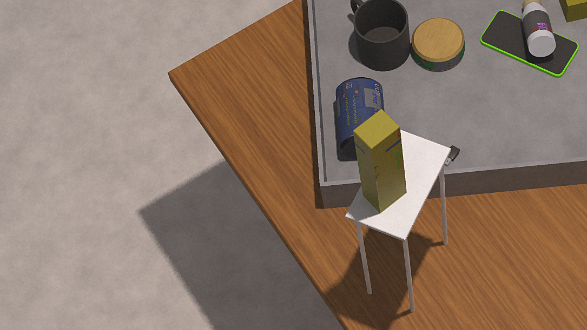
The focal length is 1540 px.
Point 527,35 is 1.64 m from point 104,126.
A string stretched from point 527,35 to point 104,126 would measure 1.64 m.
